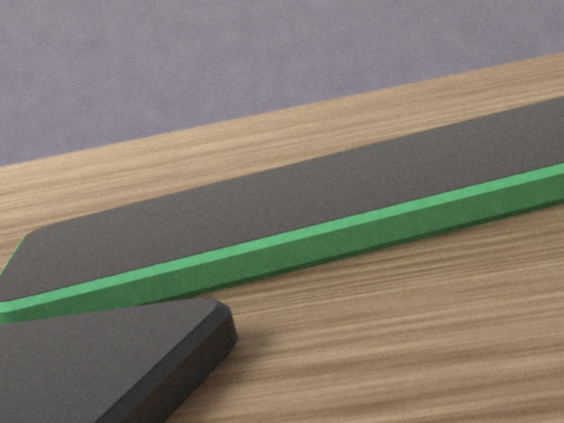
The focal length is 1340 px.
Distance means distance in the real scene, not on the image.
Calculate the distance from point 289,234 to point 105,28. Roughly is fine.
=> About 359 cm.
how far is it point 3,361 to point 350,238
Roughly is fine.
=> Around 7 cm, point to point.
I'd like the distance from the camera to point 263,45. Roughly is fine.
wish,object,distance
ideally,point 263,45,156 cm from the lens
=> About 395 cm.
